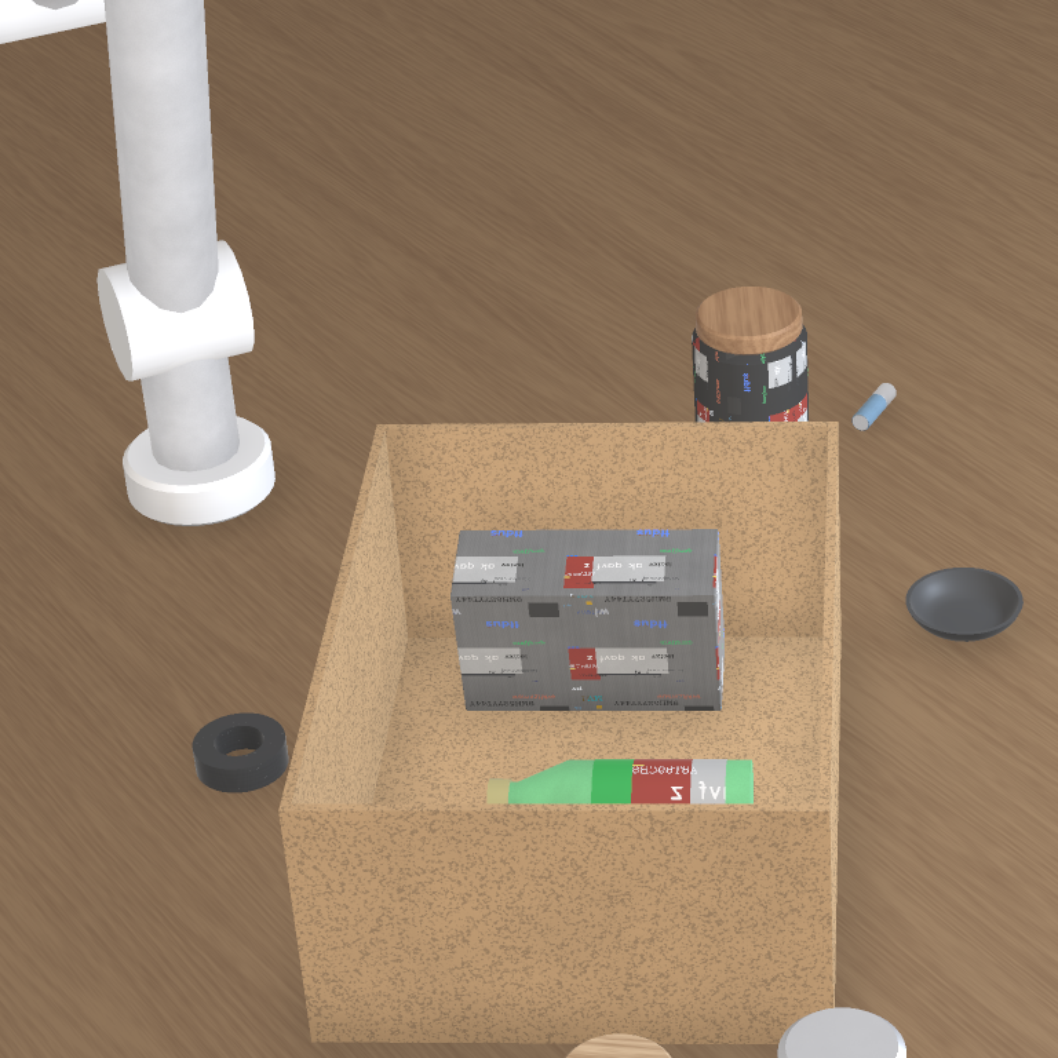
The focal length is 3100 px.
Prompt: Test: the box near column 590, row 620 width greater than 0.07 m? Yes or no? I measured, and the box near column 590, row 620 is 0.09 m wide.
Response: Yes.

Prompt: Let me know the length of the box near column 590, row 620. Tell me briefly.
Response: 0.13 m end to end.

